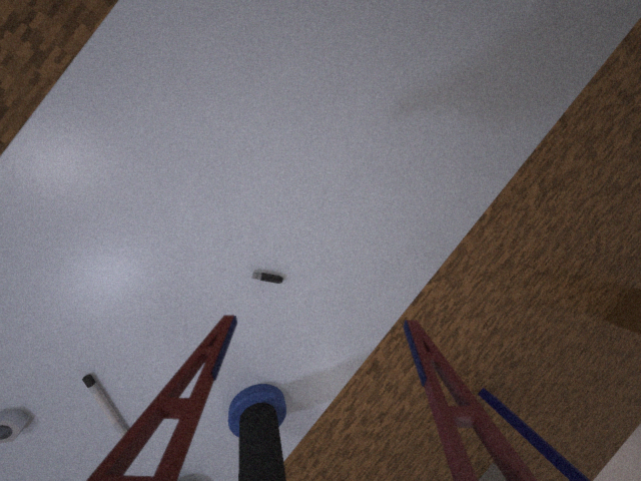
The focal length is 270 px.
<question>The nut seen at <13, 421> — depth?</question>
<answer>about 325 millimeters</answer>
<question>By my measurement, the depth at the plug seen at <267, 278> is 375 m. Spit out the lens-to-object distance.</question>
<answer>I think there's been a mix-up: it looks like 375 millimeters, not 375 m.</answer>
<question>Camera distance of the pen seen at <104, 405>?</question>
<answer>about 357 millimeters</answer>
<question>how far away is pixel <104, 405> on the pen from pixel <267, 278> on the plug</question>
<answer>about 273 millimeters</answer>
